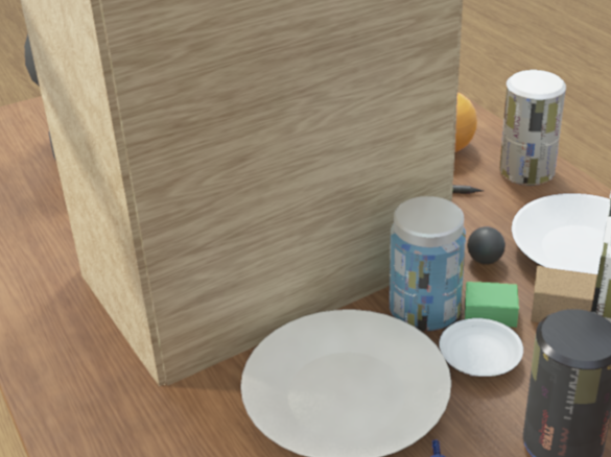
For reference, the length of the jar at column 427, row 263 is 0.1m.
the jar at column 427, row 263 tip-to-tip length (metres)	0.1
